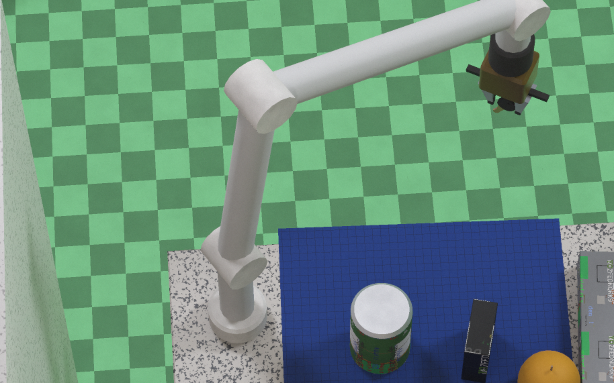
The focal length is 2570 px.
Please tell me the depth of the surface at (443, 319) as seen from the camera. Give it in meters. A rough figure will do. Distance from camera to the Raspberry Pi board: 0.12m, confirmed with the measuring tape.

3.2

